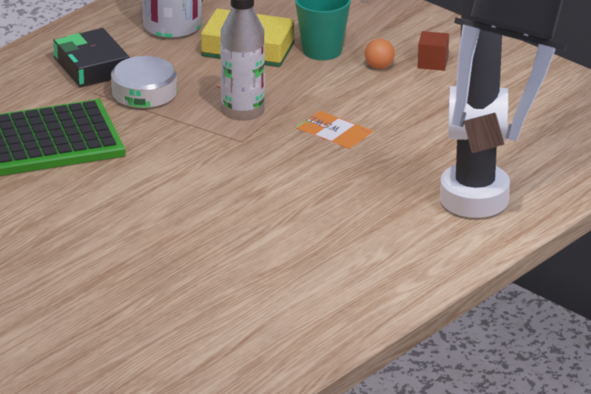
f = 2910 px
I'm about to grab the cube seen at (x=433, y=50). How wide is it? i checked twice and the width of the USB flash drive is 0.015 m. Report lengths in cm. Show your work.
Depth: about 381.1 cm
Endpoints: (417, 49), (448, 52)
Size in the image = sqrt((448 - 417)^2 + (52 - 49)^2) = 31 px
Real size = depth * size in the image / focal length = 381.1 * 31 / 2910 = 4.1 cm
